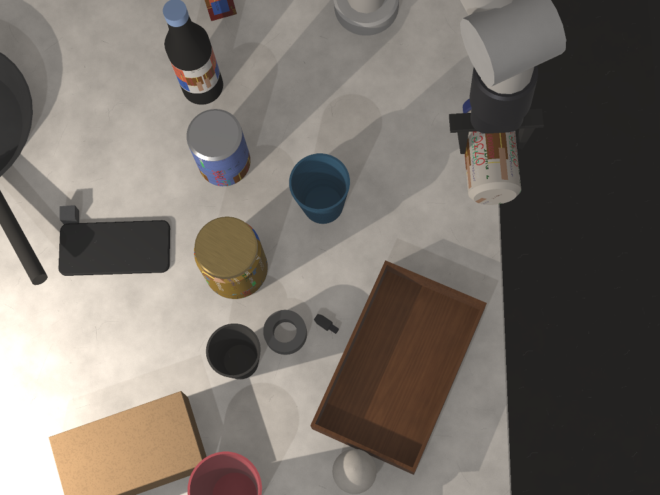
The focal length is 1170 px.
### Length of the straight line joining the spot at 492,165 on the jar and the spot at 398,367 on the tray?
34 centimetres.

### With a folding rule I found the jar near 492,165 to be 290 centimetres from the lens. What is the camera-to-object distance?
290 centimetres.

